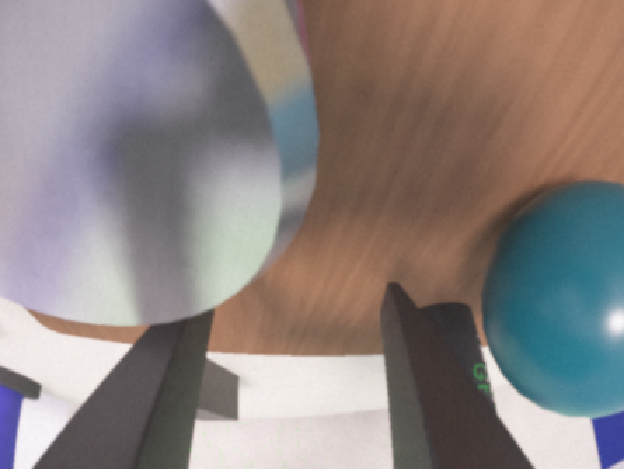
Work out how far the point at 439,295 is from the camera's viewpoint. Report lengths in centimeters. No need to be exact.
About 14 cm.
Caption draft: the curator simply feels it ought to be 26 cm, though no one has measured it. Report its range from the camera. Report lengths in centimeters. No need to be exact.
About 14 cm.
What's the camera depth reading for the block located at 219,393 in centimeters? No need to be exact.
About 19 cm.
